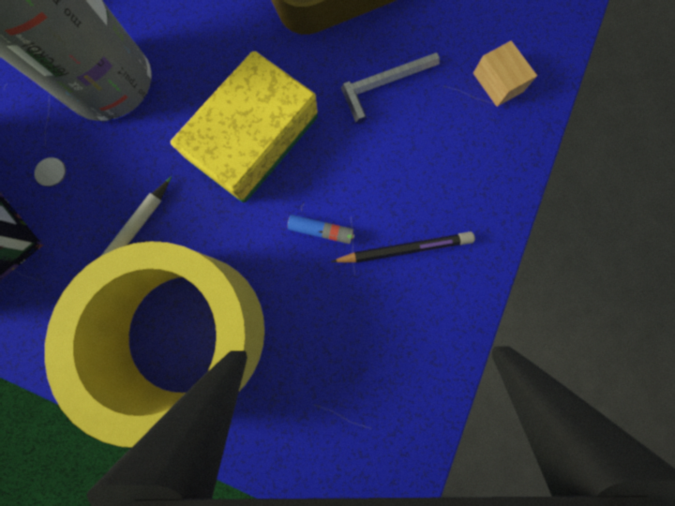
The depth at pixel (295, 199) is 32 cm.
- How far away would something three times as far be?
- 96 cm
